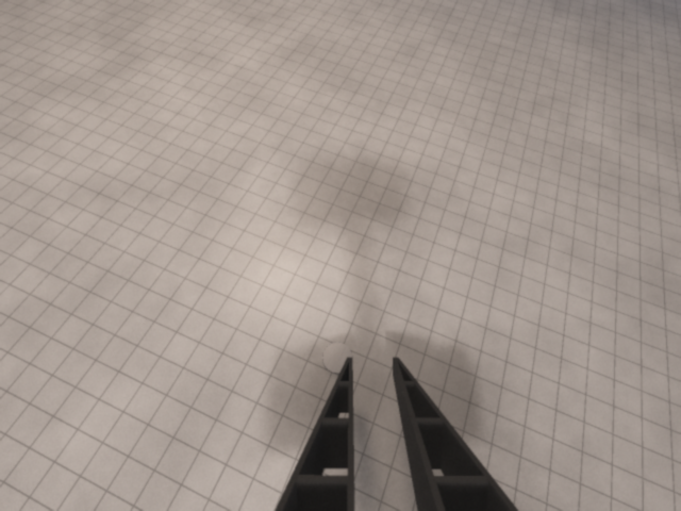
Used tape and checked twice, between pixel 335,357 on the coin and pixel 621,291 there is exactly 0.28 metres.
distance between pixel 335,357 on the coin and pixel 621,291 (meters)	0.28
